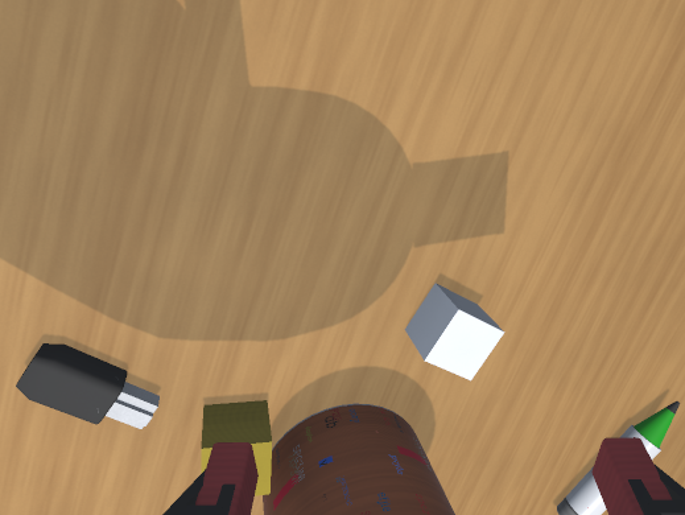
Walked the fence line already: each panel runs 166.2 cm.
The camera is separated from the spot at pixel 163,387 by 21.1 cm.
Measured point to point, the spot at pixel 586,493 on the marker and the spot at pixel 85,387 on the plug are 25 cm apart.
